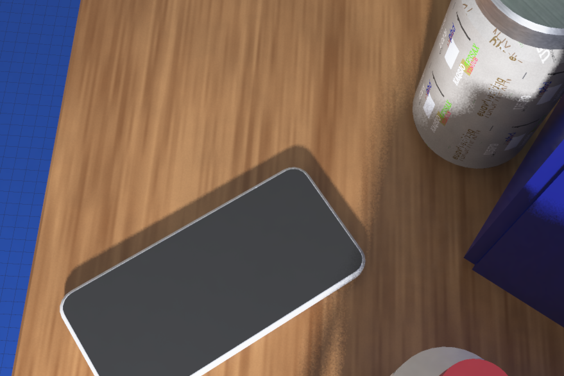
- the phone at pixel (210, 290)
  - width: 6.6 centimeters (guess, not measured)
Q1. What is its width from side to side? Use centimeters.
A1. I'd say 7.6 centimeters.

